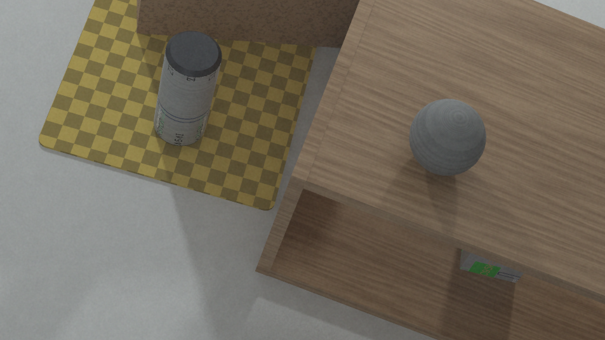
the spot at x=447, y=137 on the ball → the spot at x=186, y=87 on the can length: 274 mm.
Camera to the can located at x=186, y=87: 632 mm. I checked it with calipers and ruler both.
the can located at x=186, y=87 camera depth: 632 mm.
